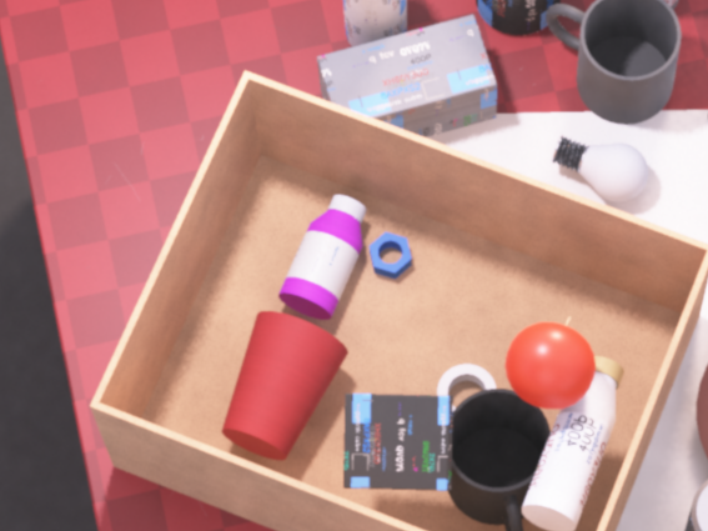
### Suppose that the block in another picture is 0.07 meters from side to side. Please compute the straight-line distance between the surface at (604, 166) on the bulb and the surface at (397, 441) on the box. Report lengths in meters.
0.32

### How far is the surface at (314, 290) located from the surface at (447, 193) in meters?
0.14

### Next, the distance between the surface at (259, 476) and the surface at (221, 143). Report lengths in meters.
0.27

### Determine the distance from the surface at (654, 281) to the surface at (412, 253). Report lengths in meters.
0.21

